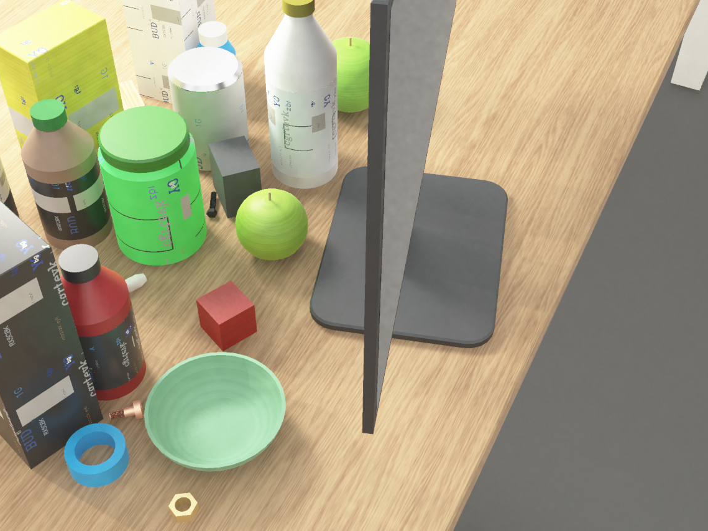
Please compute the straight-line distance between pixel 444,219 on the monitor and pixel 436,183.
I get 53 mm.
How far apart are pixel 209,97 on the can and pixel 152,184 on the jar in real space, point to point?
Somewhere around 142 mm.
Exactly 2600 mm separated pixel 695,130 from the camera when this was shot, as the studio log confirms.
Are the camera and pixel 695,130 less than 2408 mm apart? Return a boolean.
false
